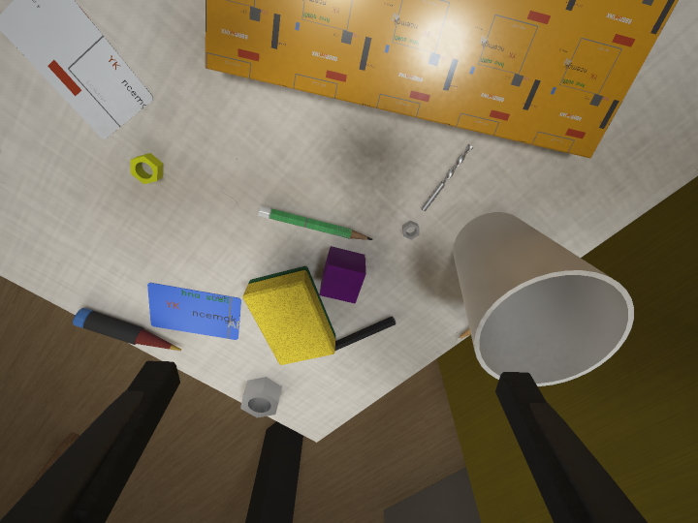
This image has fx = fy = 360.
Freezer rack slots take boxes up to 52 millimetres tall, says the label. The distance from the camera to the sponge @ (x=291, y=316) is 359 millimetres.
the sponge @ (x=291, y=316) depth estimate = 359 millimetres
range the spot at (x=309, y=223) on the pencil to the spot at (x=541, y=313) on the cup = 217 millimetres
